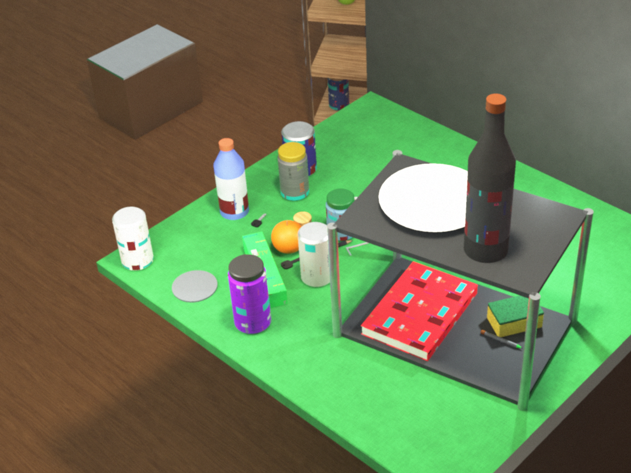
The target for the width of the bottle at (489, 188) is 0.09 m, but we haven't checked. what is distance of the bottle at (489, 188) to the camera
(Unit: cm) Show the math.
Actual size ≈ 7.4 cm
Opposite edges: (467, 177), (514, 179)
Apparent size = √((514 − 467)² + (179 − 177)²) = 47 px
Focal length ≈ 1090 px
Distance from the camera = focal length × actual size ÷ apparent size = 1090 × 7.4 ÷ 47 = 171.6 cm
